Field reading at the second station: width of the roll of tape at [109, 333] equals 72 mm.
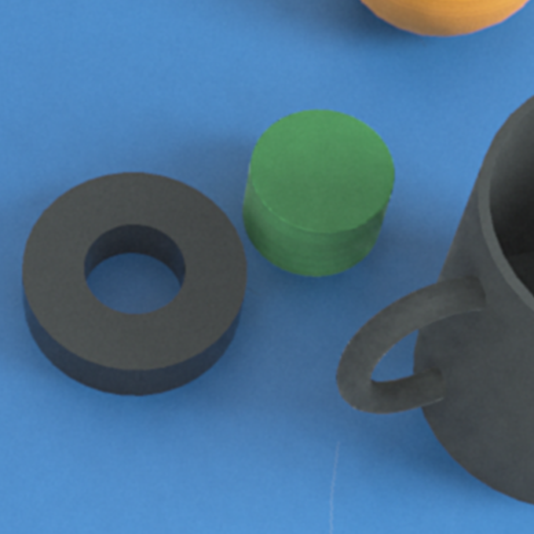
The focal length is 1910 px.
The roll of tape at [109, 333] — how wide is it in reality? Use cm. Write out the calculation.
True span ≈ 7.2 cm (from the question)
No estimate is needed, so the answer is 7.2 cm.
